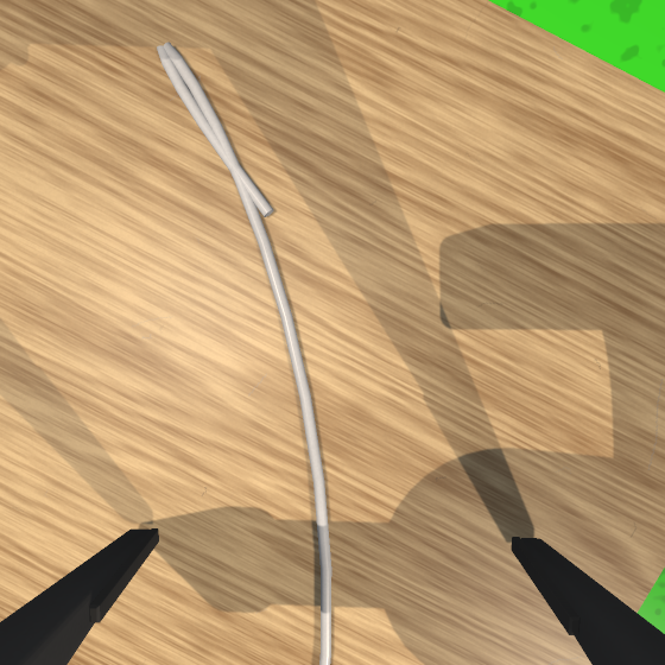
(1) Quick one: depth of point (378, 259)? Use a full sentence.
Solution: The distance from the camera to point (378, 259) is 5 inches.
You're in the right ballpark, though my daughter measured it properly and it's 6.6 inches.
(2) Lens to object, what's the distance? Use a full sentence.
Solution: Relative to the camera, point (378, 259) sits at a depth of 6.6 inches.
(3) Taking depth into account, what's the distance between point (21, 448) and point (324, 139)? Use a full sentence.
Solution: From point (21, 448) to point (324, 139) it is 6.7 inches.
